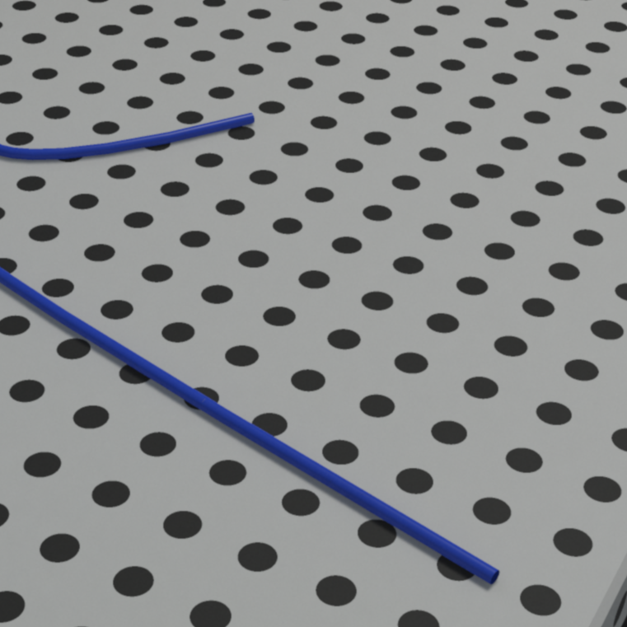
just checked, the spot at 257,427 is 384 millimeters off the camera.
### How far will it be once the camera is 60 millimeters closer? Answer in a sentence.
That would be 324 millimeters.

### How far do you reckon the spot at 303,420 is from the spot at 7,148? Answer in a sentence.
It comes to 171 millimeters.

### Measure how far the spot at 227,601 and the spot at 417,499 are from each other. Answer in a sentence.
It comes to 59 millimeters.

